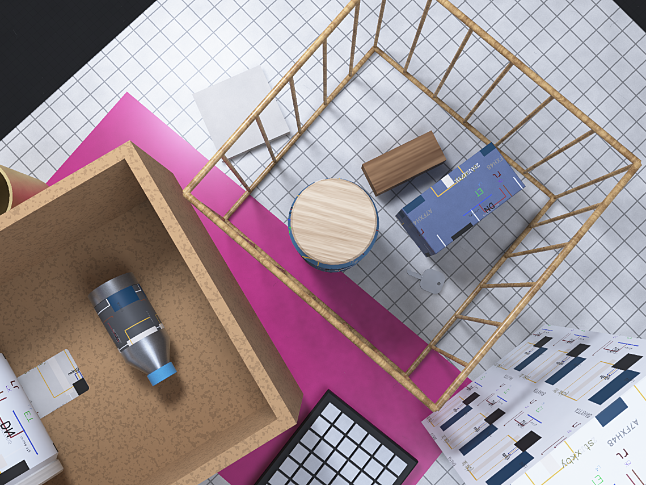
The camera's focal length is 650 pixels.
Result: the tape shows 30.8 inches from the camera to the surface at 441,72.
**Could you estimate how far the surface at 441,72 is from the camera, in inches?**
30.8 inches

